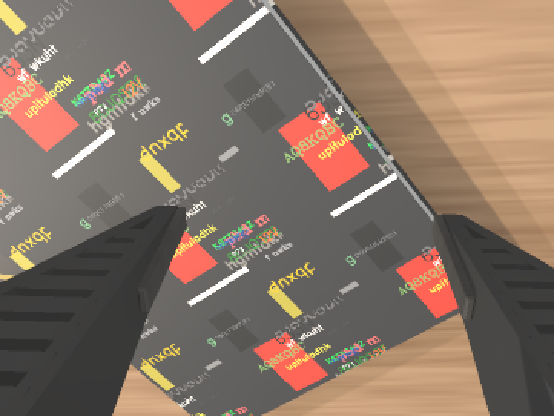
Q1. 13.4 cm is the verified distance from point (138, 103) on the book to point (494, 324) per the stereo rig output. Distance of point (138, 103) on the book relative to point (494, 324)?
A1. Straight line: 13.4 cm.

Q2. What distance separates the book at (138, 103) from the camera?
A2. 17.6 cm from the camera.

